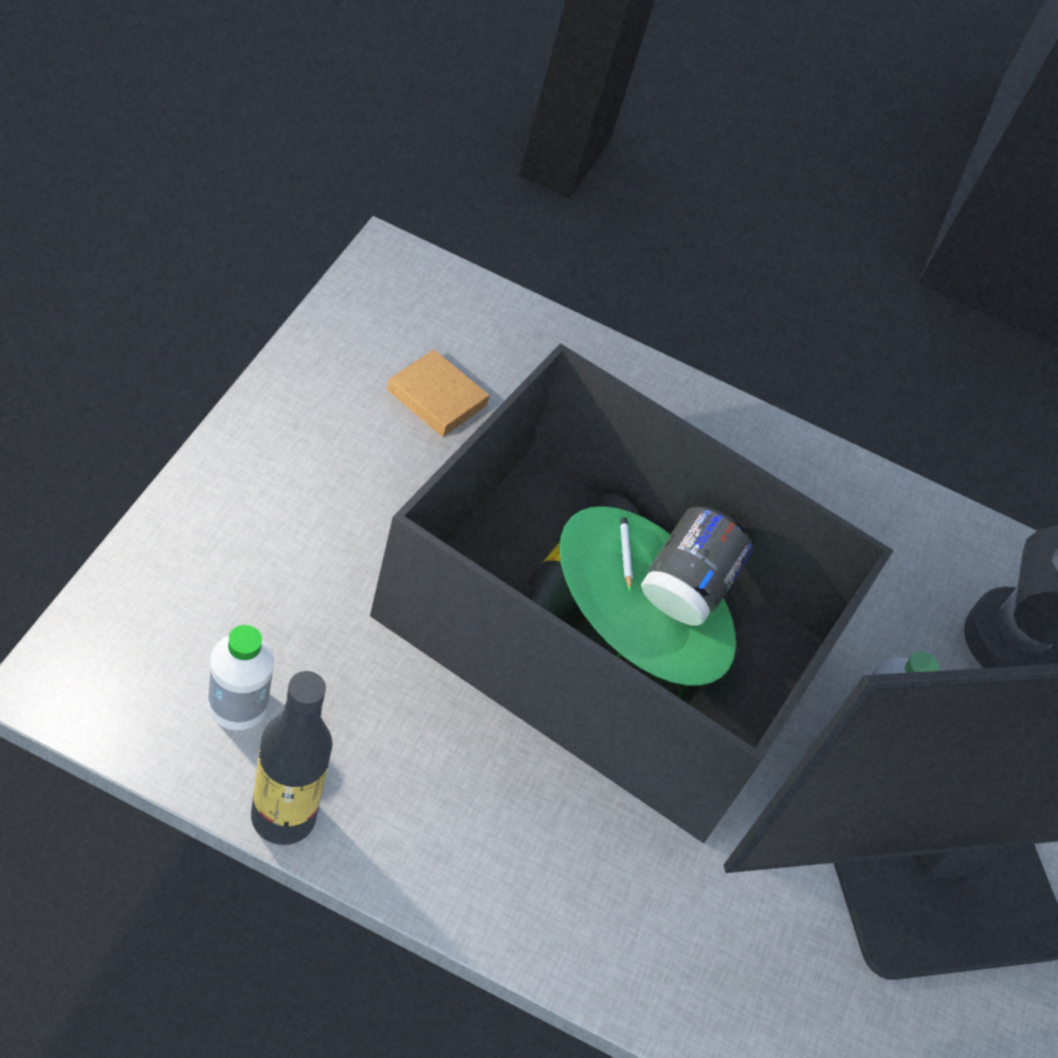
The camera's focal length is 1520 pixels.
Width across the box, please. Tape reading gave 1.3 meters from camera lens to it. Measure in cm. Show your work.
Depth ≈ 130.0 cm (your figure)
Endpoints: (407, 366), (468, 418)
Size in pixels = sqrt((468 - 407)^2 + (418 - 366)^2) = 80 px
Real size = depth * size in pixels / focal length = 130.0 * 80 / 1520 = 6.8 cm
